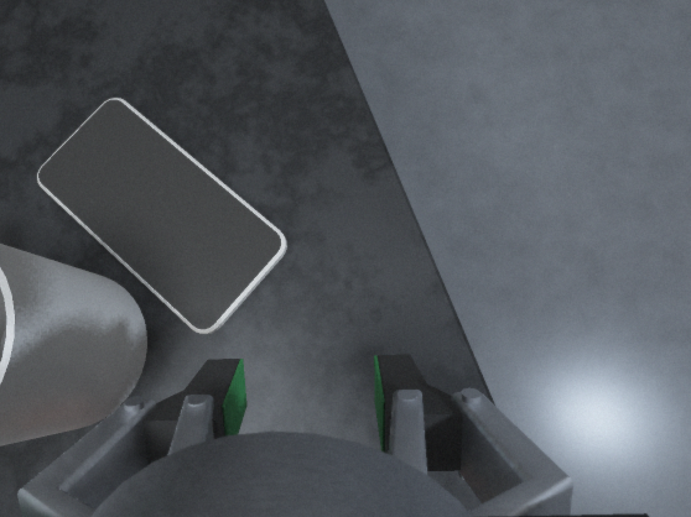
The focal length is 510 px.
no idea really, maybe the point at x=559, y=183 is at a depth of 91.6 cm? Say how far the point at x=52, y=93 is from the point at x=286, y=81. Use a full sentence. The point at x=52, y=93 and the point at x=286, y=81 are 15.1 cm apart.
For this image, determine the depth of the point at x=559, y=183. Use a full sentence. The depth of the point at x=559, y=183 is 97.3 cm.
